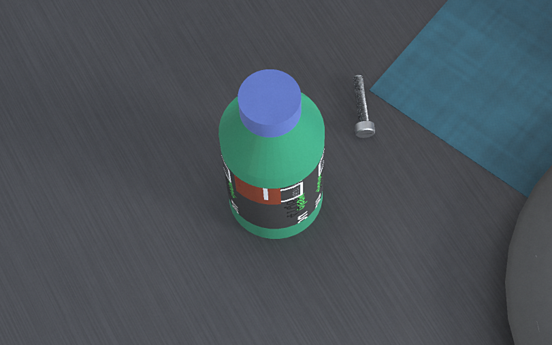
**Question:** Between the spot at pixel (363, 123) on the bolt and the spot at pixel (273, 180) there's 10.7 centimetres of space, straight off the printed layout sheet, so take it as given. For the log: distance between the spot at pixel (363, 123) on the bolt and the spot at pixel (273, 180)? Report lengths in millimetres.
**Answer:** 107 mm

